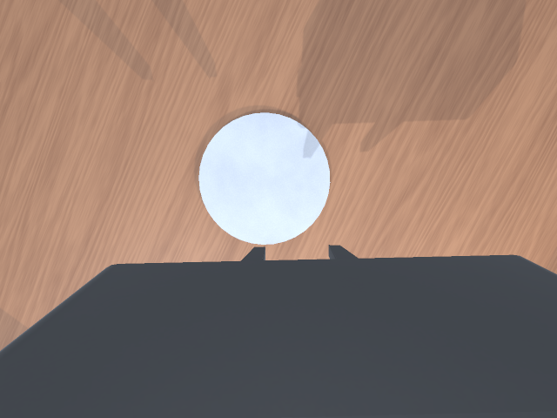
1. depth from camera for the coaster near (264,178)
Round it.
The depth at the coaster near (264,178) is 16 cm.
16 cm
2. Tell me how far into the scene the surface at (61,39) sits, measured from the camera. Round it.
~15 cm
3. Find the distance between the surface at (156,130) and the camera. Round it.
~16 cm
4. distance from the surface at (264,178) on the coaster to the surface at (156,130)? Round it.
~7 cm
